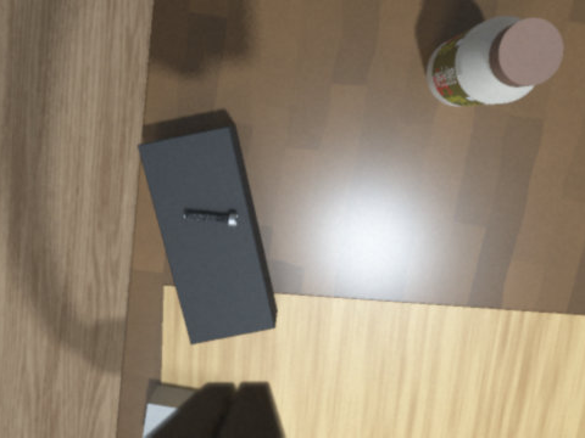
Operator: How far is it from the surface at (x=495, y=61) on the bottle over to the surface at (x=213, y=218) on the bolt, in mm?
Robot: 180 mm
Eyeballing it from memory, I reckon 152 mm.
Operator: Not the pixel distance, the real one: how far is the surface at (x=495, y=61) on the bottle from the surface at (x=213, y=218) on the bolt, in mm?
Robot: 180 mm
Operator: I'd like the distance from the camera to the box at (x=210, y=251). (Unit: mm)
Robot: 323 mm
